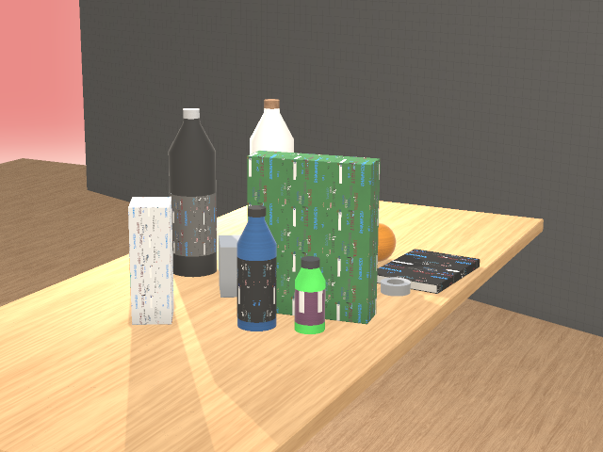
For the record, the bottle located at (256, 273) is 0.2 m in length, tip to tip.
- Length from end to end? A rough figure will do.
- 0.2 m
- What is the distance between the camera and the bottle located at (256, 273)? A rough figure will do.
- 1.7 m
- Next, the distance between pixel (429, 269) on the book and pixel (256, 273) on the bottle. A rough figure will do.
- 0.4 m
